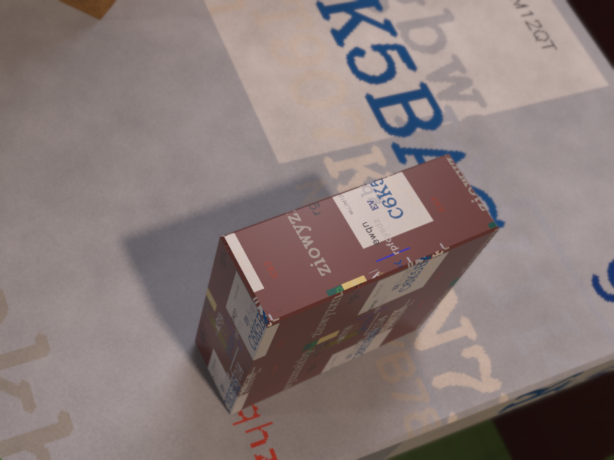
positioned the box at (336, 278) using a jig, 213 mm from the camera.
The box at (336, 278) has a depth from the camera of 213 mm.
